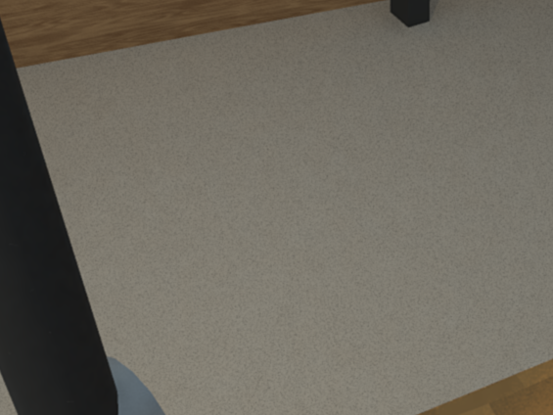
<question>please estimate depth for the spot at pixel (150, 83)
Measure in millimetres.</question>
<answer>2762</answer>
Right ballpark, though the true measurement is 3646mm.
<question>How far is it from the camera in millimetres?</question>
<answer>3646</answer>
